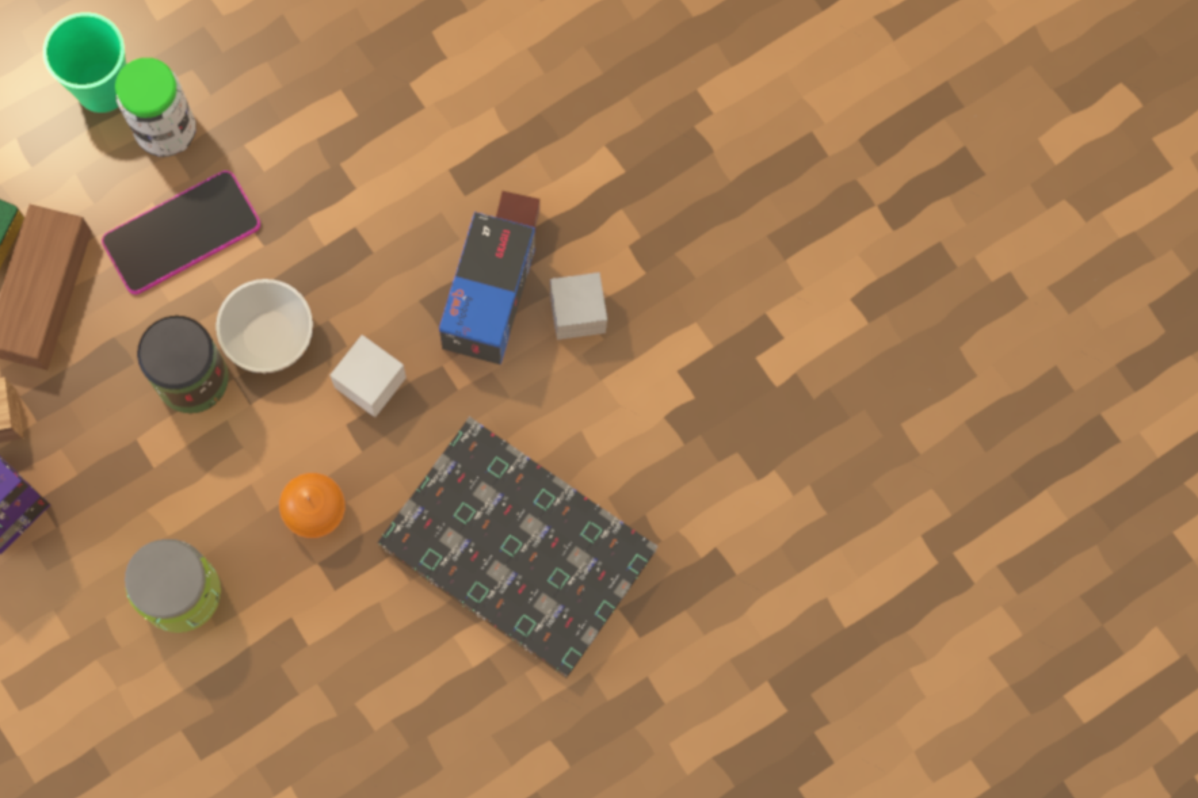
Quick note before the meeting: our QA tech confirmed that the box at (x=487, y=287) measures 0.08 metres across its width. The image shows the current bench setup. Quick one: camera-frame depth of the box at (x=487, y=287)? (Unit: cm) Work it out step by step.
Actual size ~ 8.0 cm (your figure)
Opposite edges: (454, 278), (520, 297)
Size in the image = sqrt((520 - 454)**2 + (297 - 278)**2) = 69 px
Focal length ~ 2080 px
Depth = focal length * actual size / size in the image = 2080 * 8.0 / 69 = 241.2 cm
